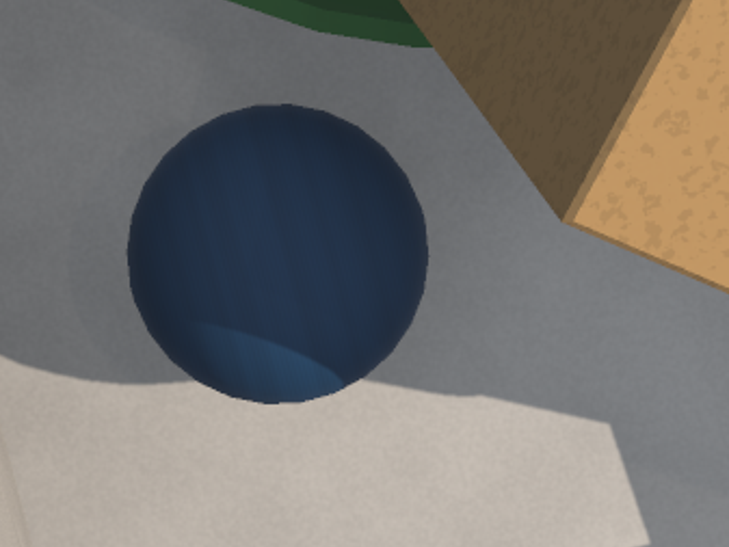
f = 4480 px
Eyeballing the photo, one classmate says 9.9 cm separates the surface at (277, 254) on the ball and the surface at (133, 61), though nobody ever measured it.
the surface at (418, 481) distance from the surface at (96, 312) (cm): 5
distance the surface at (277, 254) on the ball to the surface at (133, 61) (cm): 5.4
